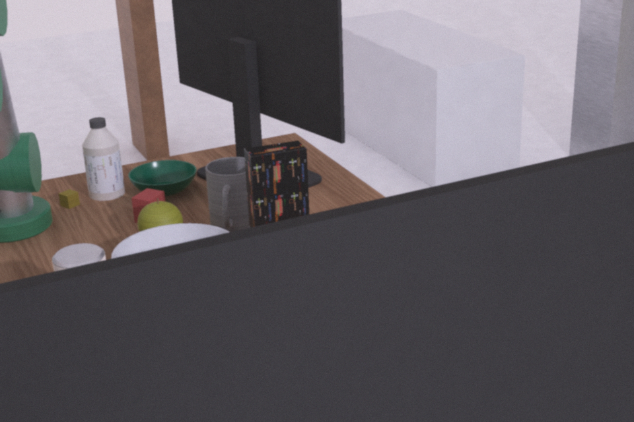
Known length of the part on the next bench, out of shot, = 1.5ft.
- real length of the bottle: 0.5ft
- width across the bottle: 0.2ft
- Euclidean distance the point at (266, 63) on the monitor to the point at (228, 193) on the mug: 1ft
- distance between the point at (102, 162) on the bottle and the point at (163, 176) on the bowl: 0.5ft
